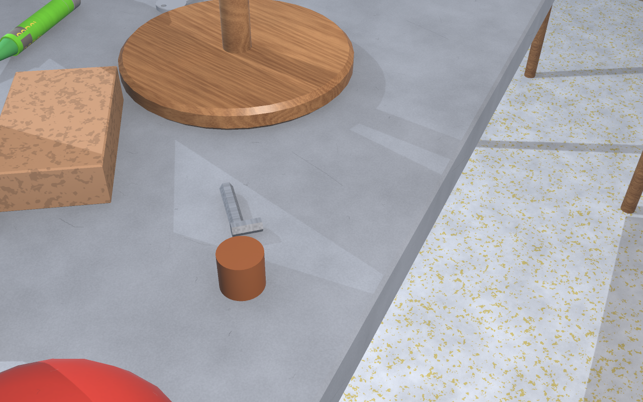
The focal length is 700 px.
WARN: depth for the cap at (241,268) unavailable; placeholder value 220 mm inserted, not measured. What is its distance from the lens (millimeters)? Estimated at 281 mm.
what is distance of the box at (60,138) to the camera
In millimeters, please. Its depth is about 338 mm.
